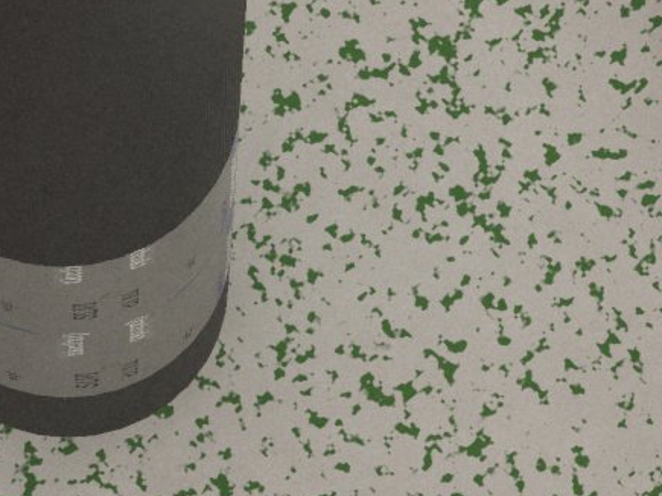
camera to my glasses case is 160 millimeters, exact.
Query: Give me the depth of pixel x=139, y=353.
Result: It's roughly 1364 millimeters from the lens.
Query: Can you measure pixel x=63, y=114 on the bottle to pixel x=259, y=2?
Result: 279 millimeters or so.
